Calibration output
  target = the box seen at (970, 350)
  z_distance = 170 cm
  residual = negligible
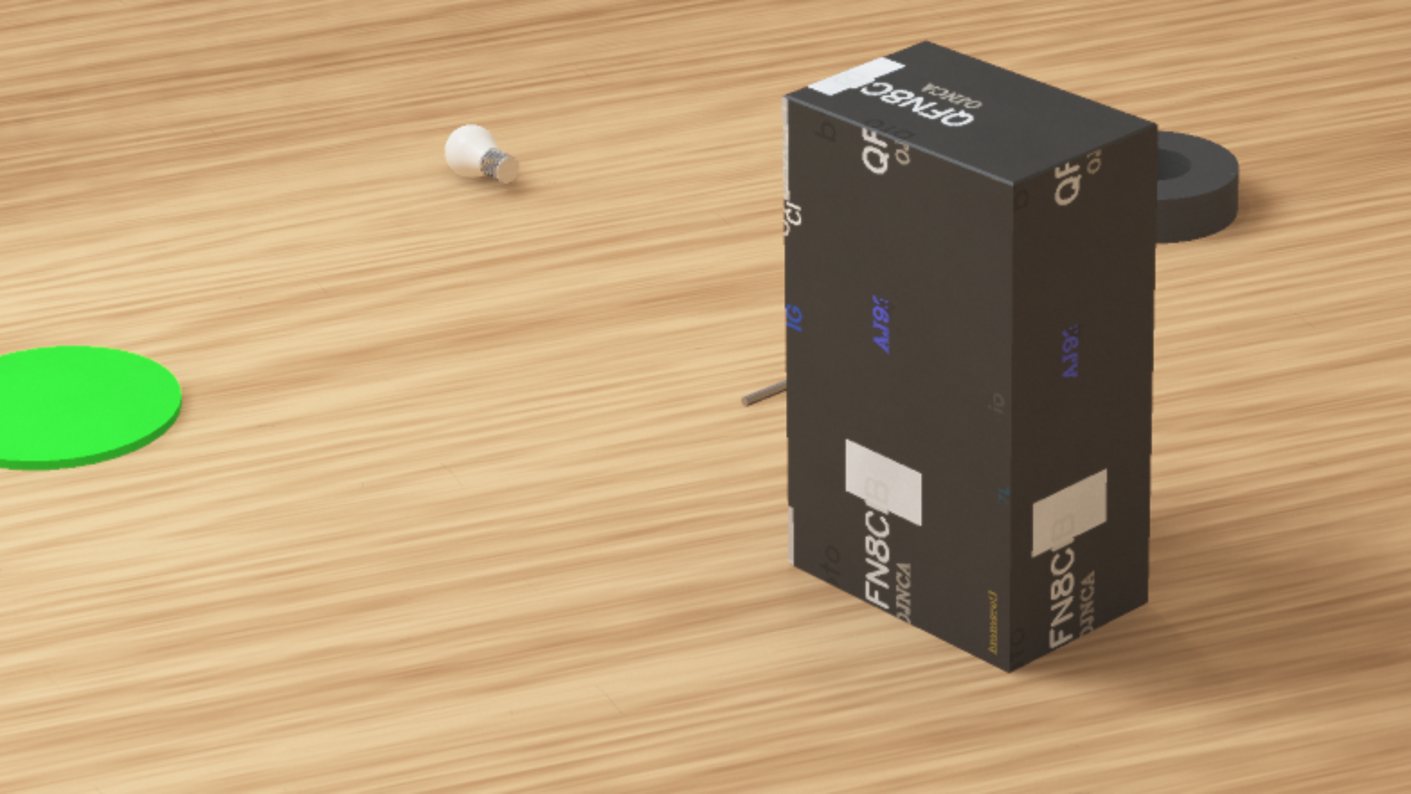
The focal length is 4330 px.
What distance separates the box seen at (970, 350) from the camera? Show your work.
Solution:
Depth = 170.0 cm, as given
There's nothing to calculate: the depth is 170.0 cm.
